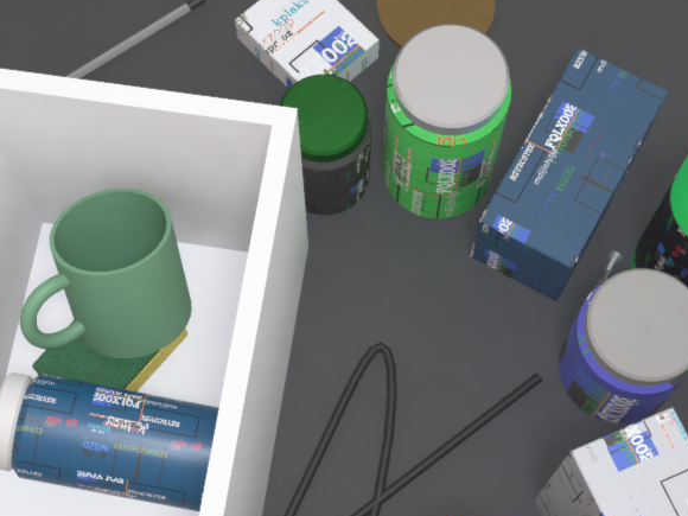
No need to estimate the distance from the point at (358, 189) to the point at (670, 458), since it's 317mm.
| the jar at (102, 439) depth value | 867mm. |
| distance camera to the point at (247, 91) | 1057mm. |
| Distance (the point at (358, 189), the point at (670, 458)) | 317mm. |
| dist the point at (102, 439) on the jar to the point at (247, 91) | 319mm. |
